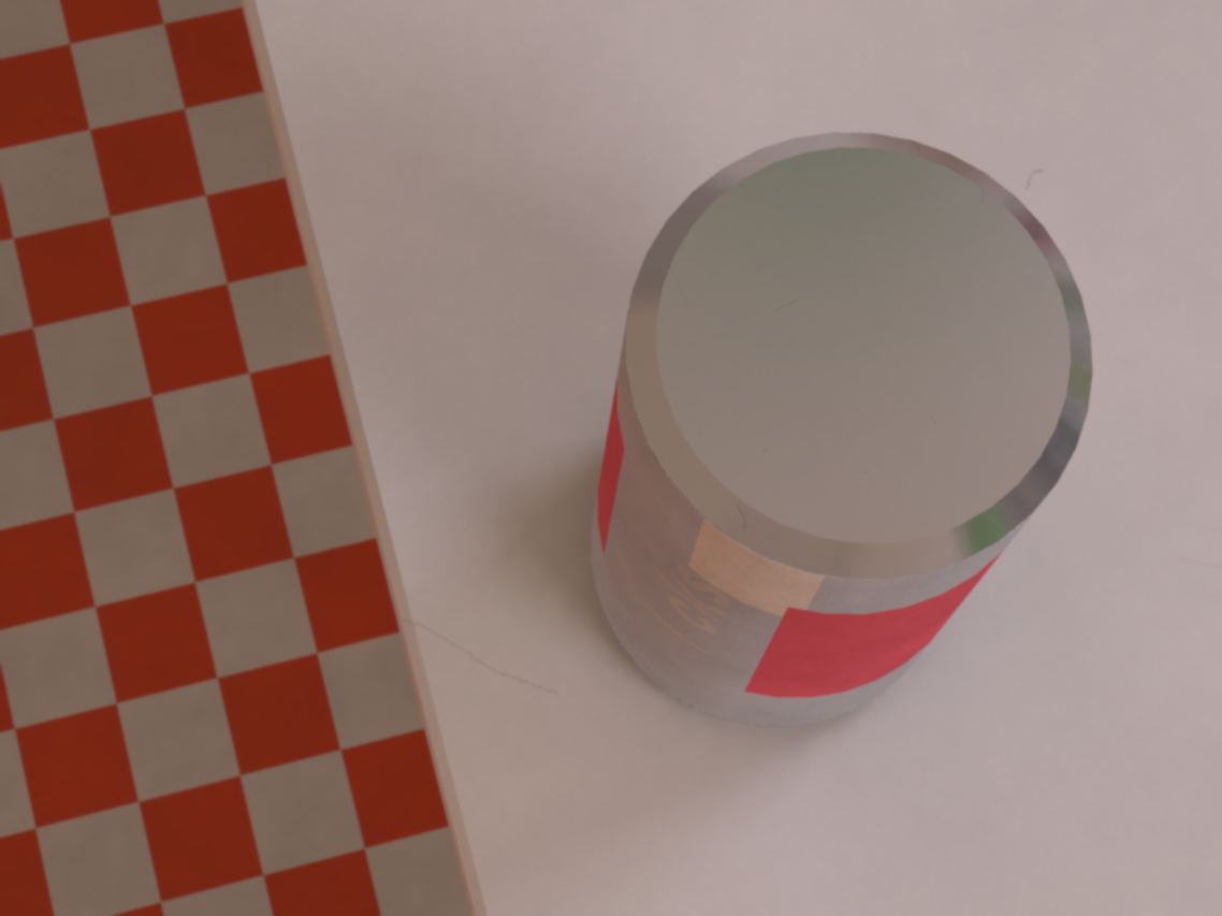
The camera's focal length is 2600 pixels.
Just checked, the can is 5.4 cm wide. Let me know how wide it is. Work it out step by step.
True span = 5.4 cm (from the question)
So the width is 5.4 cm.
